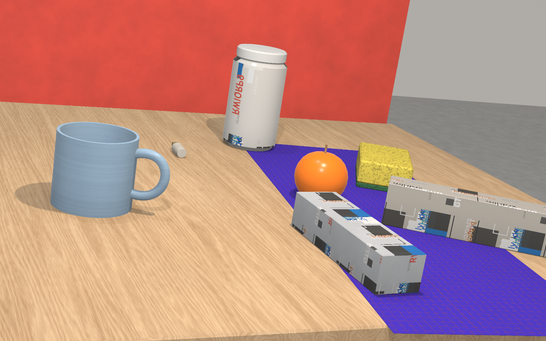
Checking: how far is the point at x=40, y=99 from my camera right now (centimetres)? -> 134.1 cm
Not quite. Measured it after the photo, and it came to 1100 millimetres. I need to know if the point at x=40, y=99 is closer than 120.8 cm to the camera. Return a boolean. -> true
